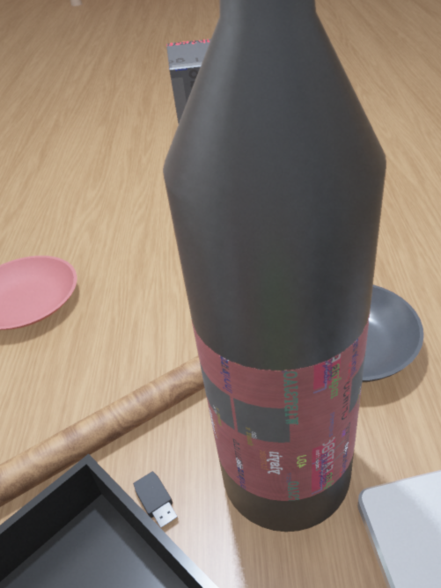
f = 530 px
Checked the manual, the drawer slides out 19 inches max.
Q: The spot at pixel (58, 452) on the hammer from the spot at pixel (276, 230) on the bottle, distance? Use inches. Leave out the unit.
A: 10.2
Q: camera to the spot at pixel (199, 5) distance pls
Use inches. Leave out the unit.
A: 52.4
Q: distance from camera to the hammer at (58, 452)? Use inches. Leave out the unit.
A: 14.4
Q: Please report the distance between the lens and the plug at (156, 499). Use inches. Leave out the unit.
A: 13.7
